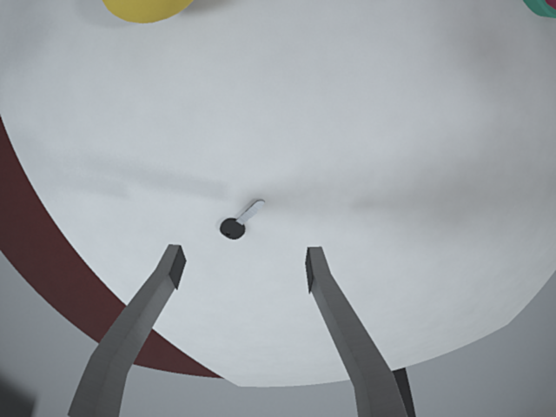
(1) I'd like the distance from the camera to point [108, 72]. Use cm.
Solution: 11.5 cm
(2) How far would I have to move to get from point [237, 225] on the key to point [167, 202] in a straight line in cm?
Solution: 6.3 cm
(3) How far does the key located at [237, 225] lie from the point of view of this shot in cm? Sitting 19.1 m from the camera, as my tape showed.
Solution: Roughly 19.1 cm. The 19.1 m figure must have the wrong number or unit.
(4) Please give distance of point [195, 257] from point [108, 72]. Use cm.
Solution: 18.3 cm
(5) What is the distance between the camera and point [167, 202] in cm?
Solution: 18.1 cm
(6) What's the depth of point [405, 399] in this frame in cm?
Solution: 87.1 cm
